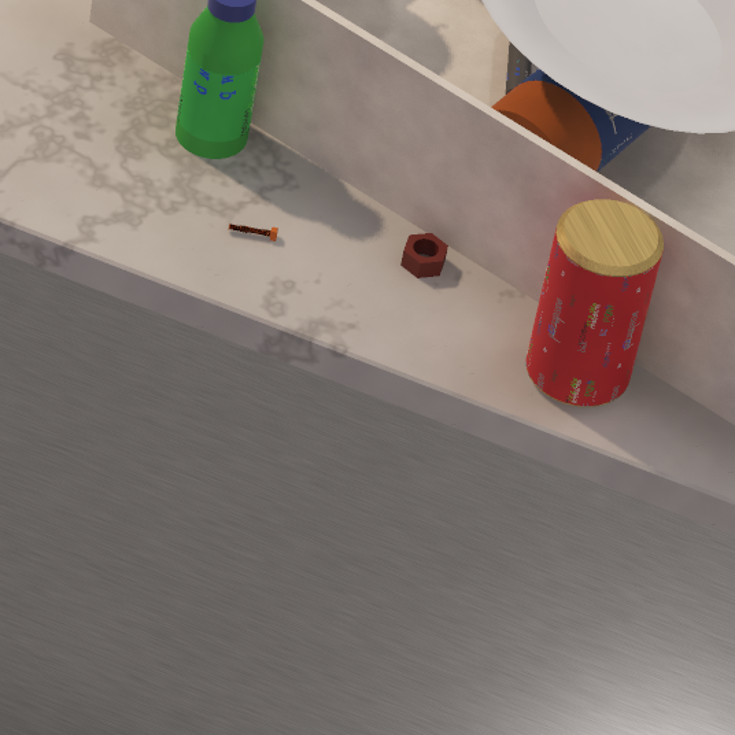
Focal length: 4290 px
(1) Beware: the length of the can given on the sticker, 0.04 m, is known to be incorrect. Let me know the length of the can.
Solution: ~0.13 m
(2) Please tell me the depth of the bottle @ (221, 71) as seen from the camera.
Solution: ~2.7 m
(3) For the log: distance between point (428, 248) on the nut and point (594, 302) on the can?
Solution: ~0.18 m
